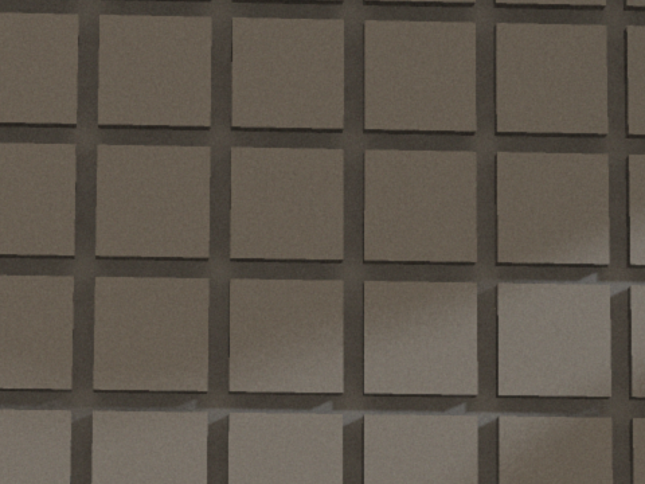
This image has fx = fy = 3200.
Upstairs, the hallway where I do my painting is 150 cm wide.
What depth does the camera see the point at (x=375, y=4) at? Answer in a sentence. The point at (x=375, y=4) has a depth from the camera of 46 cm.
